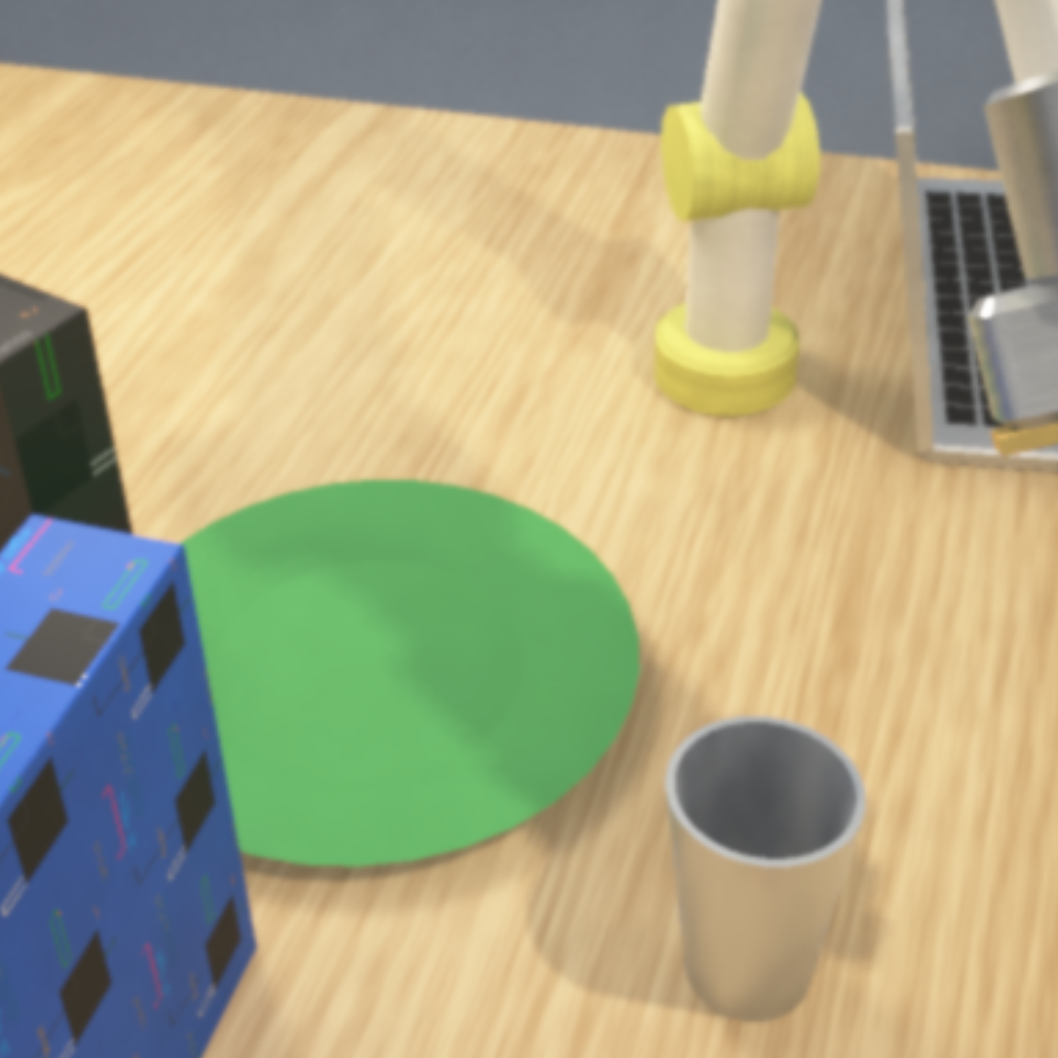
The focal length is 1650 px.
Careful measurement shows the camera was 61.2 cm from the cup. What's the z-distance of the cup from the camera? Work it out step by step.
Distance from the camera = 61.2 cm (as stated)
There's nothing to calculate: the depth is 61.2 cm.
